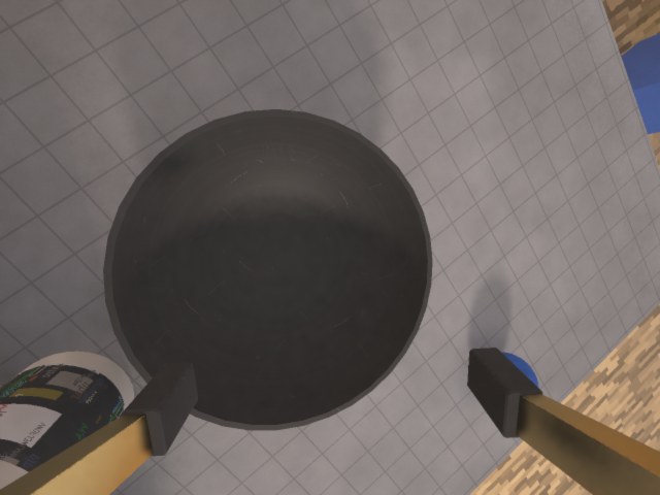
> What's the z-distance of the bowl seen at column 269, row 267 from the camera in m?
Approx. 0.199 metres
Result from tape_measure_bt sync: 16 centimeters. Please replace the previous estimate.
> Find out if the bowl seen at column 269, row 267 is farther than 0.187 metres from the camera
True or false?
False
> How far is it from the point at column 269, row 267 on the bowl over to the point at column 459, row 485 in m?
Approx. 0.209 metres
